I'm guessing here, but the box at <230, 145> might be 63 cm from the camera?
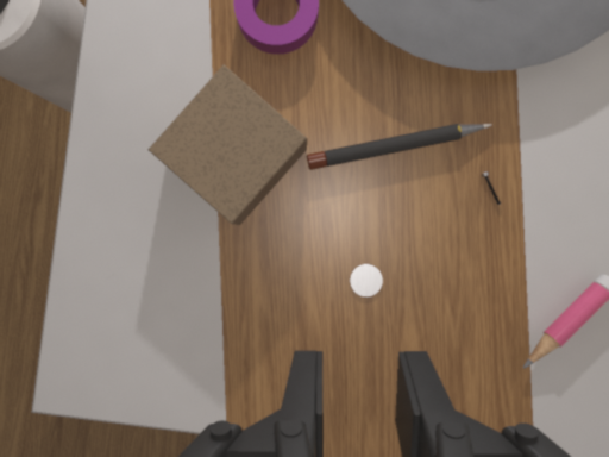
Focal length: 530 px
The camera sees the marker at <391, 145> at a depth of 36.5 cm.
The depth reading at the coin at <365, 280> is 37.3 cm.
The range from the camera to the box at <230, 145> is 33 cm.
